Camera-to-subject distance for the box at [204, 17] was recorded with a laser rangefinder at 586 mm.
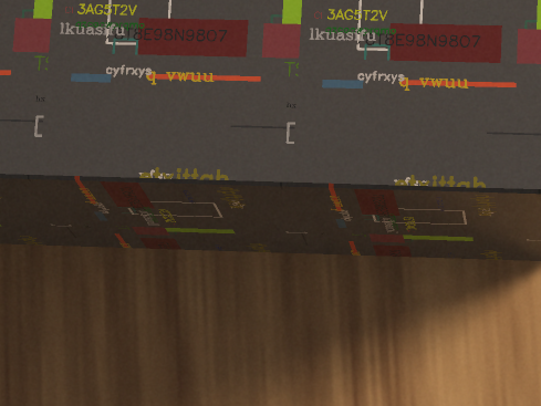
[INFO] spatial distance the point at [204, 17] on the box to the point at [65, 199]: 51 mm
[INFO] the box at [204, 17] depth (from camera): 586 mm
